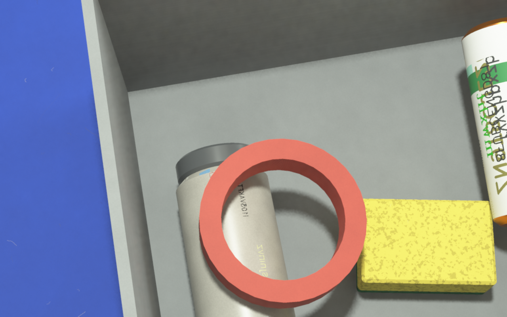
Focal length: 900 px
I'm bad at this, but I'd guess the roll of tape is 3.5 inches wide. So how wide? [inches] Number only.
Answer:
4
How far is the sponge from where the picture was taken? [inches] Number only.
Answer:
23.5
